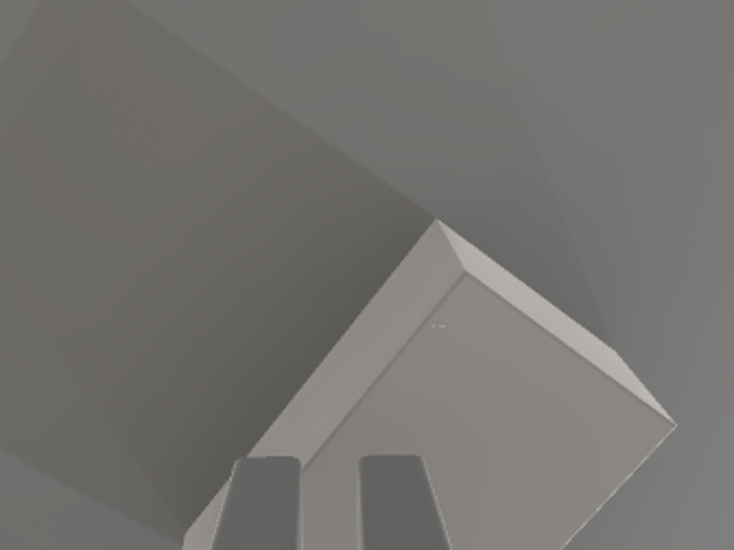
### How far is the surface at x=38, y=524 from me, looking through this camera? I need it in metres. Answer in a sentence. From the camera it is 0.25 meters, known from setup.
The range from the camera to the surface at x=38, y=524 is 0.25 meters.

